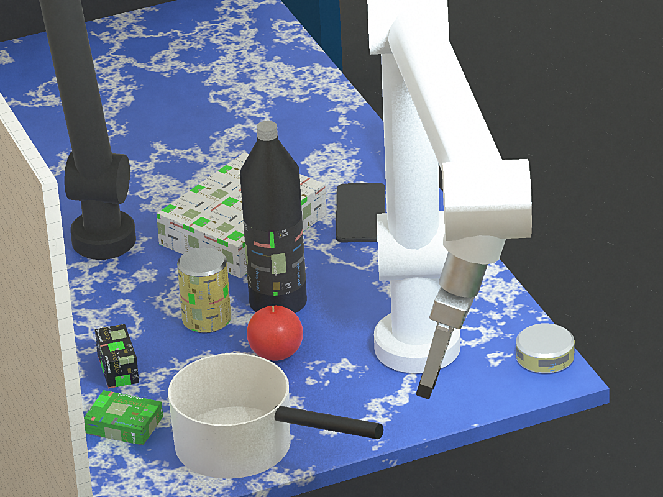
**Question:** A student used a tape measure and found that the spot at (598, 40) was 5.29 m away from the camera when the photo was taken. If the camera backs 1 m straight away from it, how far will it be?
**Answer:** 6.29 m

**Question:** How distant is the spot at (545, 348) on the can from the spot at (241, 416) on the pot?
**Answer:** about 0.38 m

